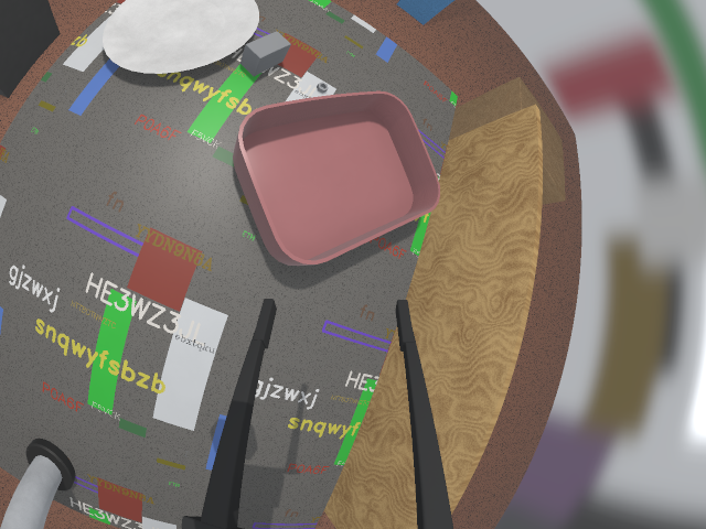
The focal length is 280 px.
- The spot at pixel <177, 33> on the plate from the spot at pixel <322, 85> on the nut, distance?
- About 0.268 metres
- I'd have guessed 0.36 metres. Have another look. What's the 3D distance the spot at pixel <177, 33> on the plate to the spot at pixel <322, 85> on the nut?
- About 0.268 metres
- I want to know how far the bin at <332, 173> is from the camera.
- About 0.397 metres
